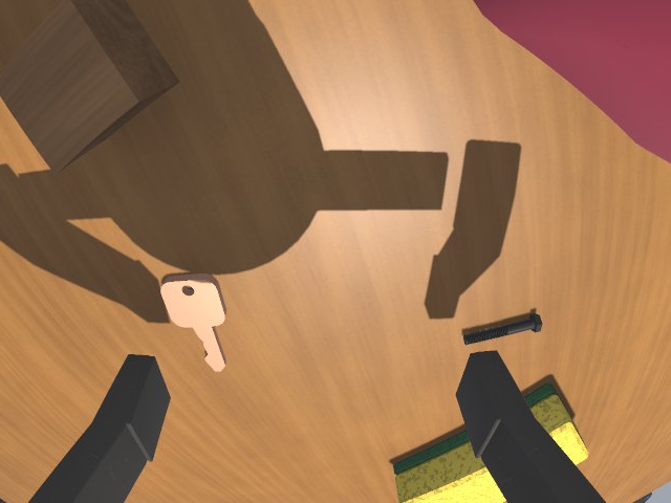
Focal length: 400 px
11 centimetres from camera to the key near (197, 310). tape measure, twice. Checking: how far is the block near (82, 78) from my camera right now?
5 centimetres

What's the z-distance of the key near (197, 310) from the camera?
11 centimetres

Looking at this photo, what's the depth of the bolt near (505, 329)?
12 centimetres

